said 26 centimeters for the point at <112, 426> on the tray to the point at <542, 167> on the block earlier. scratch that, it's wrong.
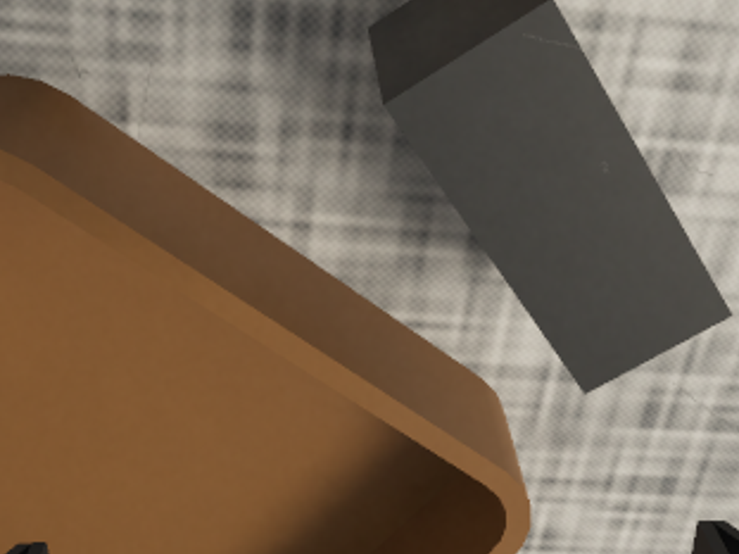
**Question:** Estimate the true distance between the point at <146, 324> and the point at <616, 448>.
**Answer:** approx. 10.3 centimeters

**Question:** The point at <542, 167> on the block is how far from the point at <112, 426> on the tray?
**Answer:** approx. 10.7 centimeters

